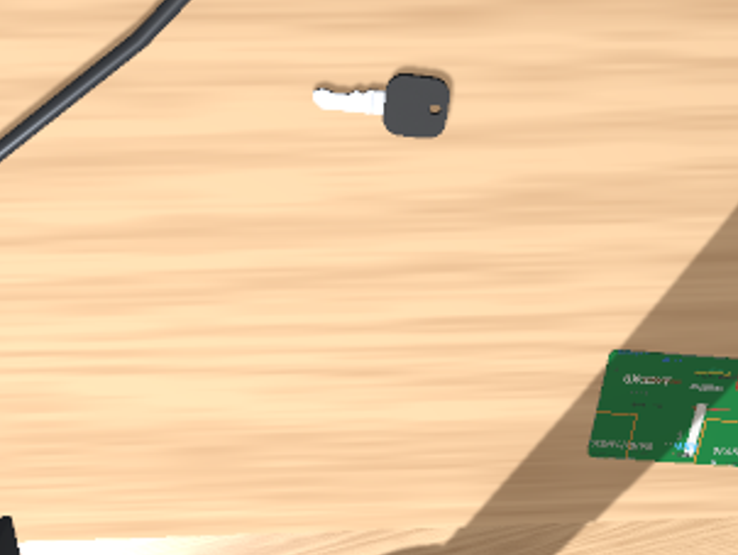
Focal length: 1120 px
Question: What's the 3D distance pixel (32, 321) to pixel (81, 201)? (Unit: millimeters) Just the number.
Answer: 56

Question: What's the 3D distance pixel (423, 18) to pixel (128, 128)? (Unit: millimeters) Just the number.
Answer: 109

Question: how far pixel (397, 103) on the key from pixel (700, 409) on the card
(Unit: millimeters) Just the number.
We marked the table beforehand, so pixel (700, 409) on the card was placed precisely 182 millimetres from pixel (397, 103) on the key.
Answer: 182

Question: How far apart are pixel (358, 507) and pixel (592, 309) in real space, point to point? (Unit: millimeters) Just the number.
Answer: 135

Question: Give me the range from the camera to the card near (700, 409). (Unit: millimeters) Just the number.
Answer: 450

